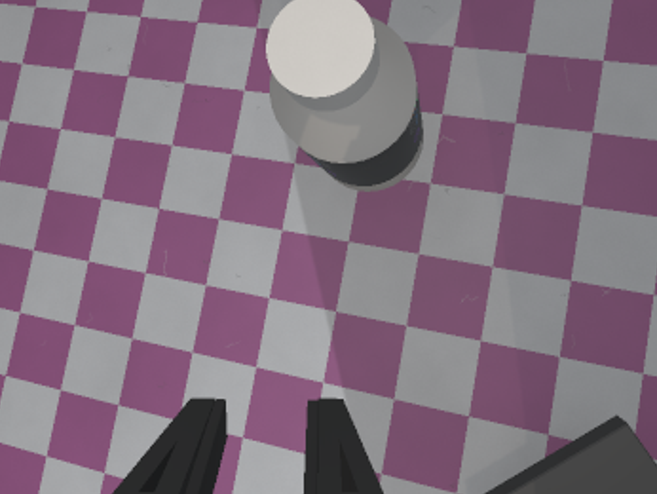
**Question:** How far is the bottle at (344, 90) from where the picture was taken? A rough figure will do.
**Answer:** 15 centimeters.

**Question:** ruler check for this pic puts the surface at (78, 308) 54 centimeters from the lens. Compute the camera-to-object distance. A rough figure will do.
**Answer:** 54 centimeters.

